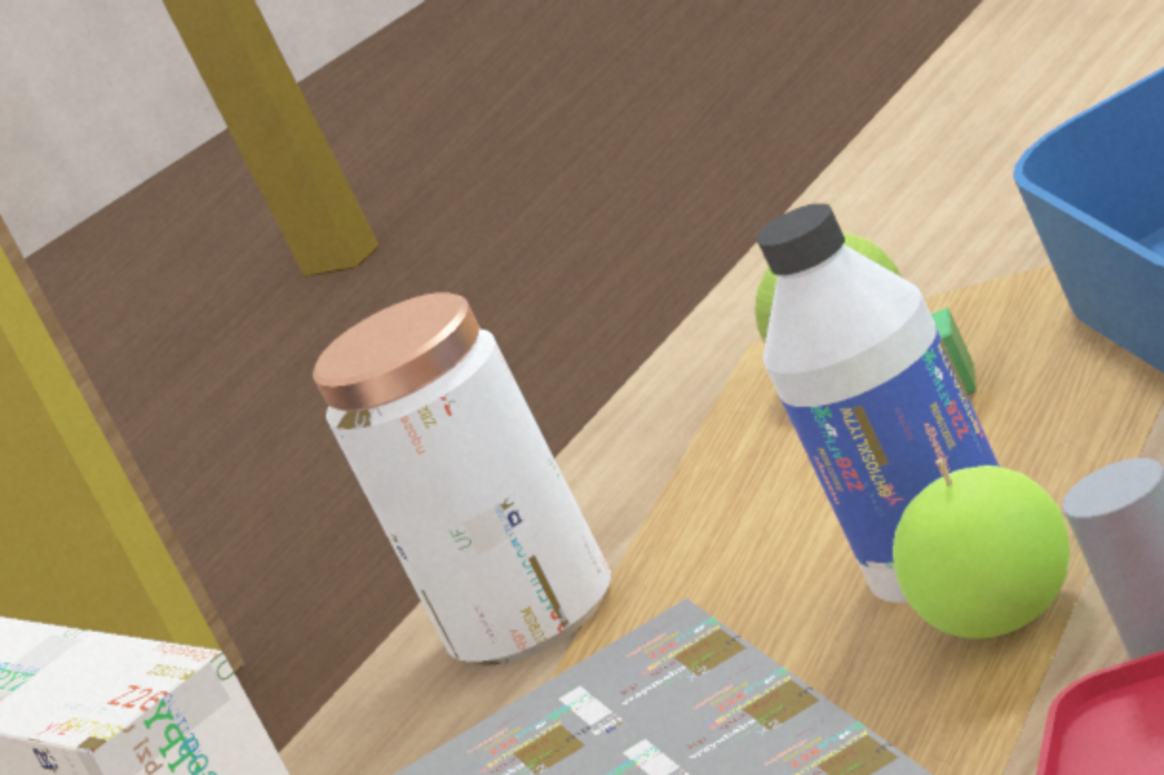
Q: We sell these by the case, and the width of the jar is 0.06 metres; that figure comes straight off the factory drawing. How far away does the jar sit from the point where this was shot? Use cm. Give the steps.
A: Actual size ≈ 6.0 cm (your figure)
Edge pixels: (380, 521), (542, 440)
Size in the image = √((542 - 380)² + (521 - 440)²) = 181 px
Focal length ≈ 4450 px
Depth = focal length · actual size / size in the image = 4450 · 6.0 / 181 = 147.5 cm
